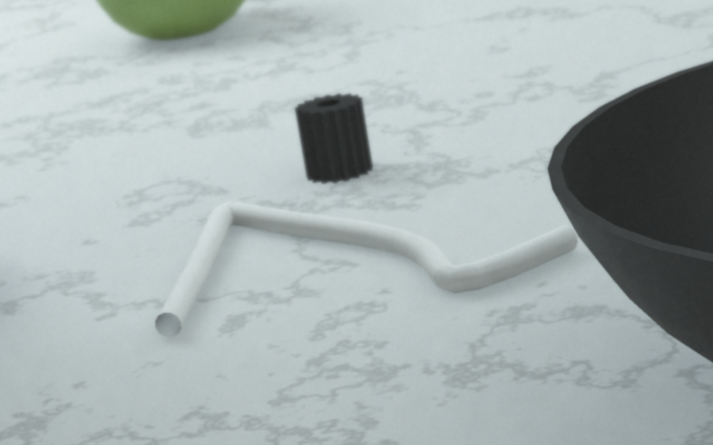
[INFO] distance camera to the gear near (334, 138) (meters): 0.599
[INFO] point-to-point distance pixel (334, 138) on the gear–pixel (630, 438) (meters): 0.22
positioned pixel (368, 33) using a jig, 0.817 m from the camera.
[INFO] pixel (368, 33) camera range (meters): 0.817
